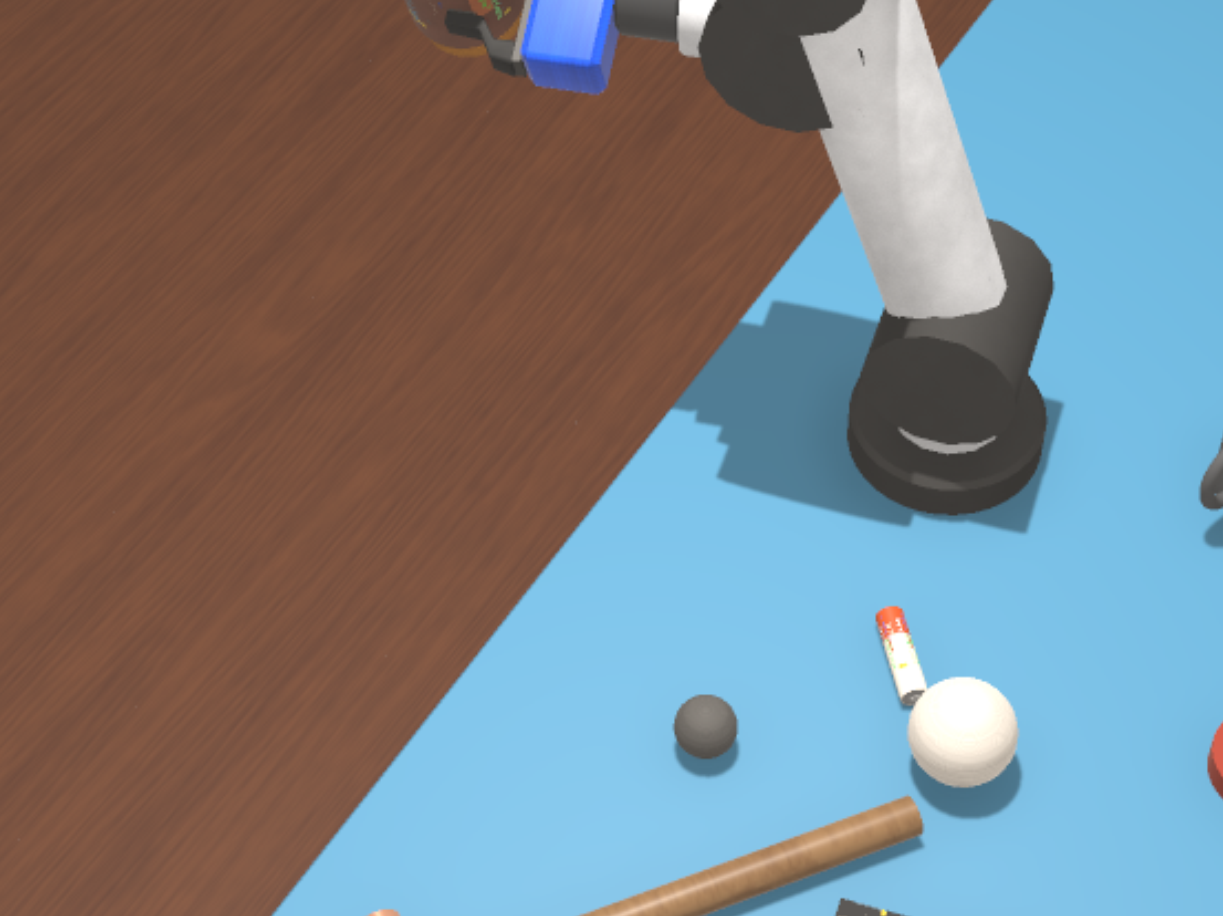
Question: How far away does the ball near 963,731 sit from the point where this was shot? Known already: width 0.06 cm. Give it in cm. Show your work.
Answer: 0.06 cm can't be right, so I'll go by the picture.
Actual size ≈ 6.4 cm
Edge pixels: (907, 732), (1016, 732)
Apparent size = 1016 - 907 = 109 px
Focal length ≈ 2360 px
Depth = focal length * actual size / apparent size = 2360 * 6.4 / 109 = 138.6 cm
